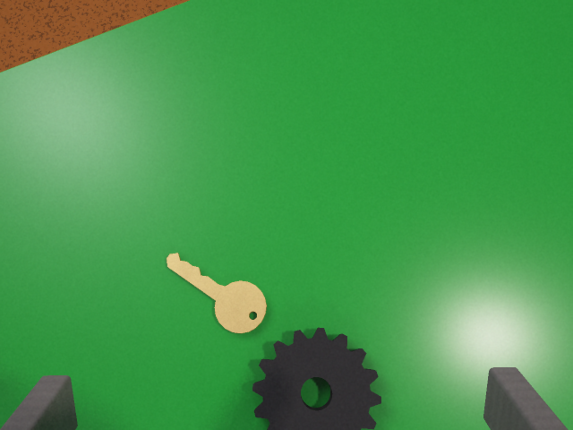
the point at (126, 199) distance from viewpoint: 10 inches
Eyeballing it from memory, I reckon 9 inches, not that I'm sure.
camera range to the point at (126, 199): 10 inches
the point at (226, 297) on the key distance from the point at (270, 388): 2 inches
